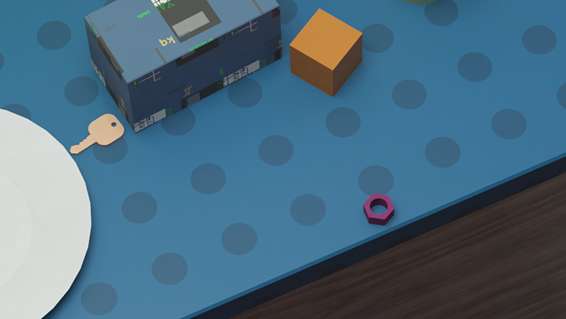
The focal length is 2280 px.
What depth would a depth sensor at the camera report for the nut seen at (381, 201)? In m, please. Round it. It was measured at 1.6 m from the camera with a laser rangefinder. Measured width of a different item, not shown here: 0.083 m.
1.6 m
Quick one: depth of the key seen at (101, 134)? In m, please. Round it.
1.6 m
